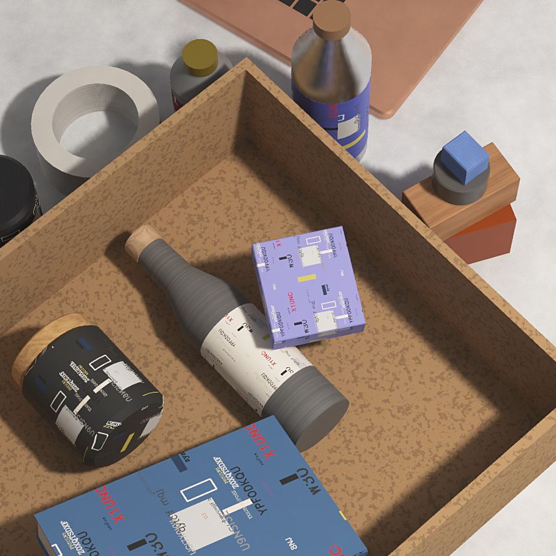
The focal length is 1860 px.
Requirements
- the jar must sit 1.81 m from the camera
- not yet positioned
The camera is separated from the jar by 1.47 m.
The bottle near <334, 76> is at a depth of 1.5 m.
